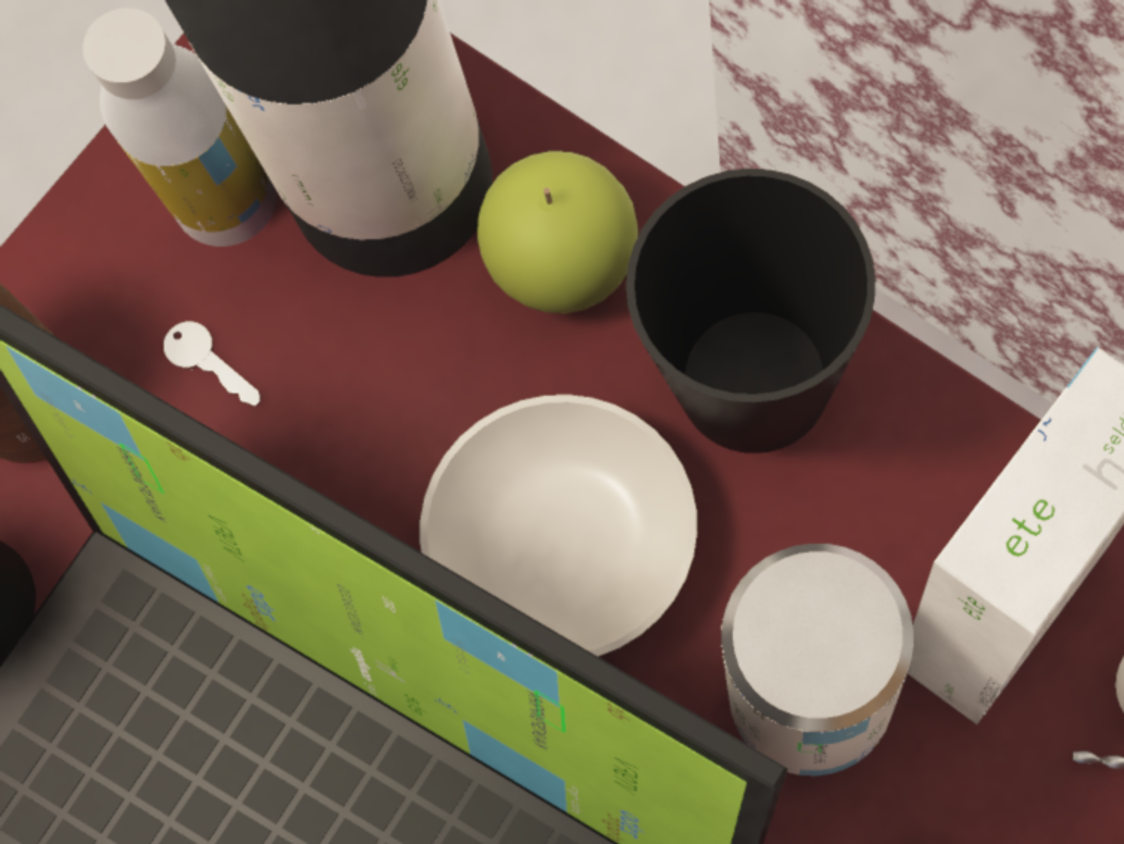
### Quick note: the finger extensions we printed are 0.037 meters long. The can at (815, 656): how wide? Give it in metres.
Approx. 0.063 meters

